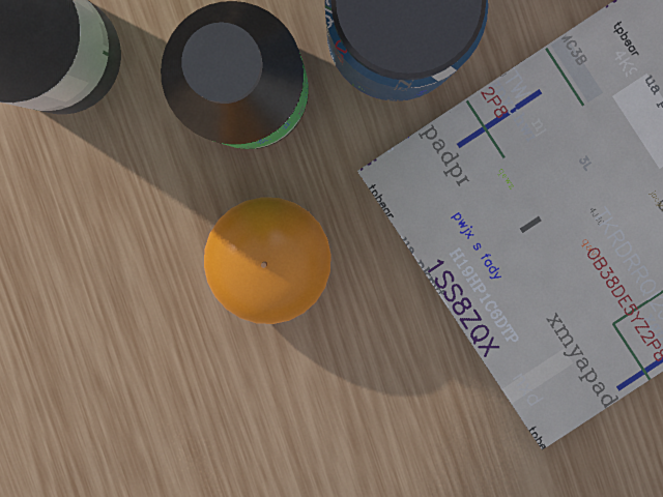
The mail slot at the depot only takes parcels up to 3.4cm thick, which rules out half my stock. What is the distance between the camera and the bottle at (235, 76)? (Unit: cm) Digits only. 54.4
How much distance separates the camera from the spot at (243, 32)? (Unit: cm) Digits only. 54.3
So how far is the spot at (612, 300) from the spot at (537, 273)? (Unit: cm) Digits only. 4
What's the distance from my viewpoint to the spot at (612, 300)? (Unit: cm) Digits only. 71.5
